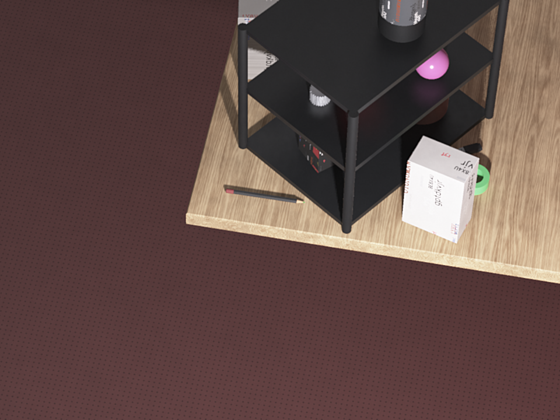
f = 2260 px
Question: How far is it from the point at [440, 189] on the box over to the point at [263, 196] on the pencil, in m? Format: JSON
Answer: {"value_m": 0.32}

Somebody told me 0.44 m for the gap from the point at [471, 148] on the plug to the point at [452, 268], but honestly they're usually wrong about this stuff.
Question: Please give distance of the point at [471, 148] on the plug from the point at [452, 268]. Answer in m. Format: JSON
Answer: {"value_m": 0.82}

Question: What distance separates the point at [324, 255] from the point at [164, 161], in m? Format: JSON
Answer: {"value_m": 0.41}

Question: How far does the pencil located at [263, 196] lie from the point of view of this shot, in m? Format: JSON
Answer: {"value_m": 3.76}

